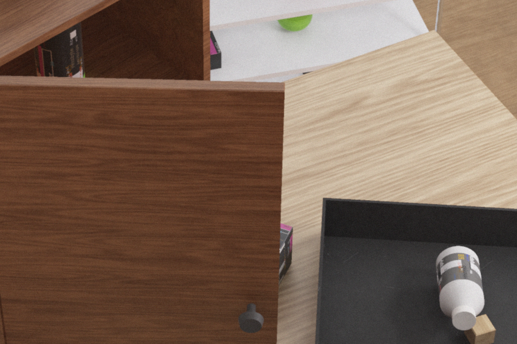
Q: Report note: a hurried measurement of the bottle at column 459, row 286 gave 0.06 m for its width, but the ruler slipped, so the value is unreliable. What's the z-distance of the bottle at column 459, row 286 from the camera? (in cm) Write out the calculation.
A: Physical size: about 5.6 cm
Edges: (438, 290), (482, 285)
Apparent size = sqrt((482 - 438)^2 + (290 - 285)^2) = 44 px
Focal length: about 1720 px
Depth = focal length * physical size / apparent size = 1720 * 5.6 / 44 = 218.9 cm
